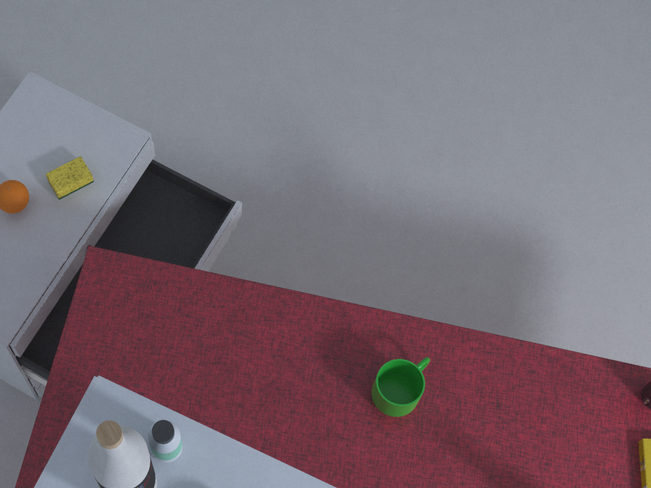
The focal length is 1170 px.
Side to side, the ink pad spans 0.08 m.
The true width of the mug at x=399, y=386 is 0.09 m.
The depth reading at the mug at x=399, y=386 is 2.17 m.
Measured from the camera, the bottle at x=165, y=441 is 1.56 m away.
